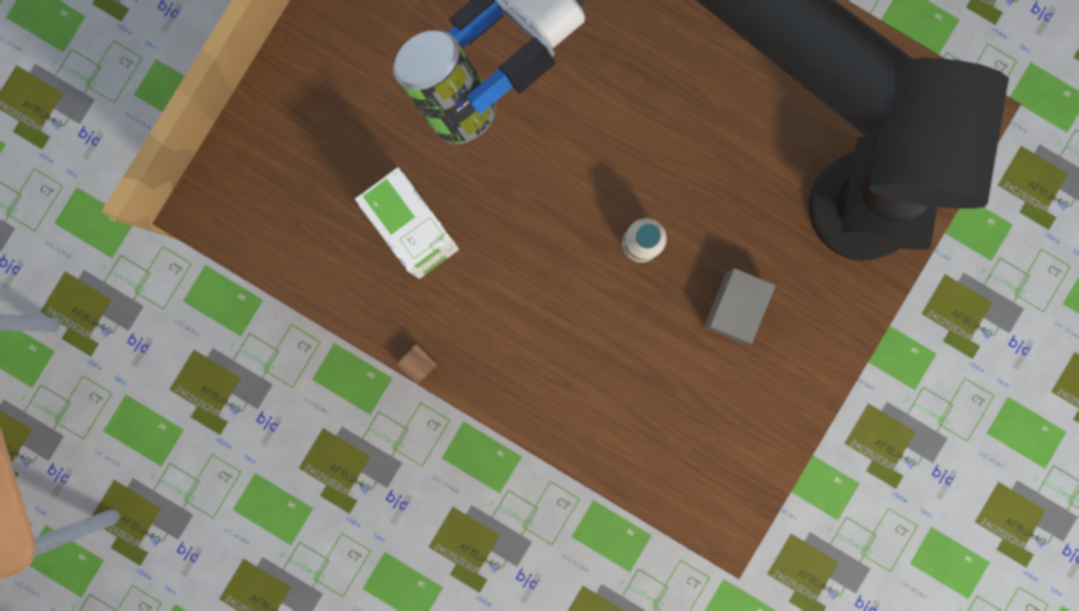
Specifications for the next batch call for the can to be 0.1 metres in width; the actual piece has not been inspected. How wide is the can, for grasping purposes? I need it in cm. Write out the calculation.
Distance from the camera ≈ 139.5 cm
Edge pixels: (416, 105), (474, 67)
Size in pixels = √((474 − 416)² + (105 − 67)²) = 69 px
Focal length ≈ 1350 px
Real size = distance from the camera × size in pixels / focal length = 139.5 × 69 / 1350 = 7.1 cm
